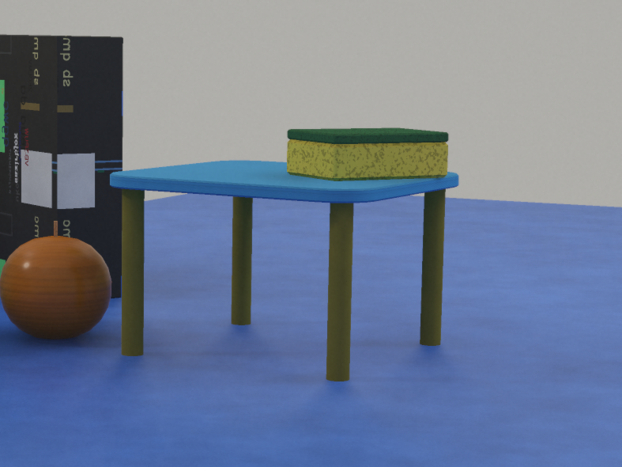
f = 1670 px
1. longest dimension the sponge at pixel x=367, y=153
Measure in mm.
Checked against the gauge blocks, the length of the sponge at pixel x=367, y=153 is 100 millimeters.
100
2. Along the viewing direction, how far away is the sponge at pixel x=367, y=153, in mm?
1012
